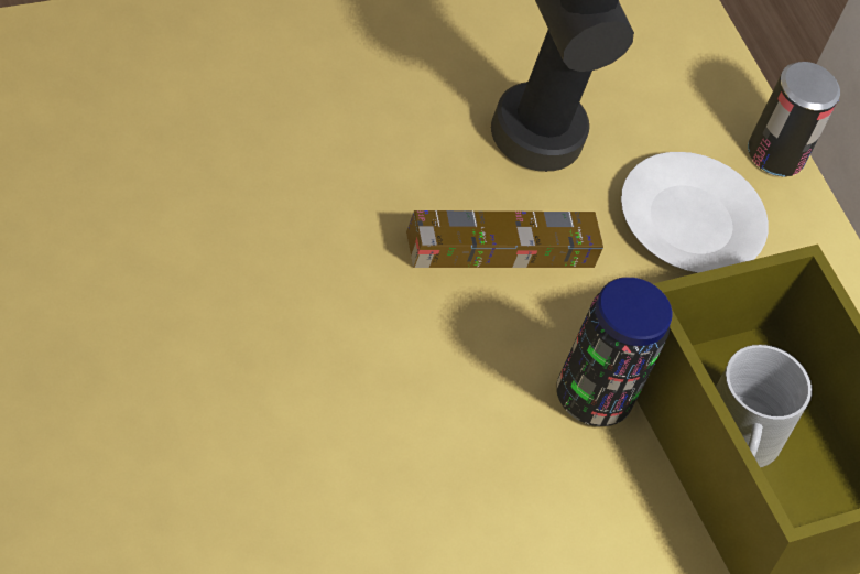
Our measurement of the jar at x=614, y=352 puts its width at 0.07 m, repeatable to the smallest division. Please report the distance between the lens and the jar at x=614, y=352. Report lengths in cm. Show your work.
True size = 7.0 cm (as stated)
Edge pixels: (579, 334), (650, 370)
Size in pixels = sqrt((650 - 579)^2 + (370 - 334)^2) = 80 px
Focal length ≈ 2750 px
Depth = focal length * true size / size in pixels = 2750 * 7.0 / 80 = 240.6 cm
